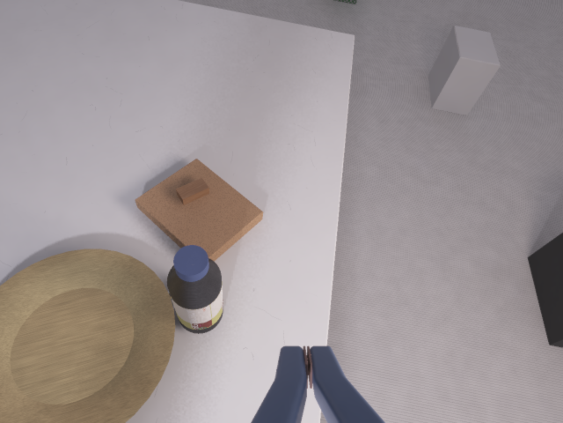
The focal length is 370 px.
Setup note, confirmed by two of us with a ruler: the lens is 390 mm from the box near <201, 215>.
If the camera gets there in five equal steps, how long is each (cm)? 7.8
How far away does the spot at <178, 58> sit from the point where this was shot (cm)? 56
